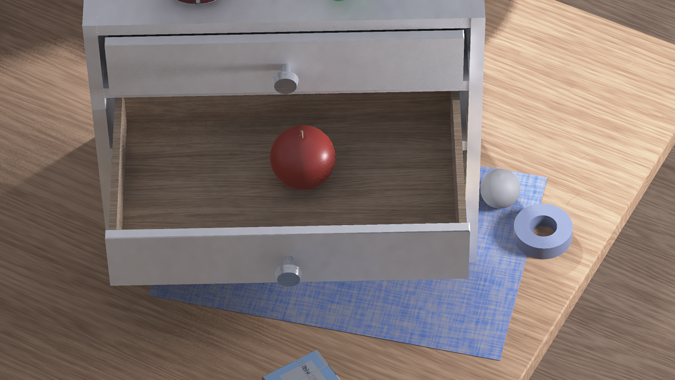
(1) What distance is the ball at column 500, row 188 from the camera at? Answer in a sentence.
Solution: Along the camera's viewing axis, the ball at column 500, row 188 is 337cm out.
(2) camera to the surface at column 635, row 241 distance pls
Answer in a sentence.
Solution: In camera coordinates, the surface at column 635, row 241 has a depth of 450cm.
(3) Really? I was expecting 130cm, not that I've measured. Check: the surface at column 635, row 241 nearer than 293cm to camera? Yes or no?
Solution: No
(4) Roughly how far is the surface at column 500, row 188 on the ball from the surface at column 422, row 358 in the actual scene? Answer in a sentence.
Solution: Measured in 3D, the distance from the surface at column 500, row 188 on the ball to the surface at column 422, row 358 is 24cm.
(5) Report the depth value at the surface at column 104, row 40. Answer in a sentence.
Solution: The depth at the surface at column 104, row 40 is 305cm.
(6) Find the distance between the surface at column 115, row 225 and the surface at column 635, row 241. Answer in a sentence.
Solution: The segment joining the surface at column 115, row 225 and the surface at column 635, row 241 has a length of 162cm.
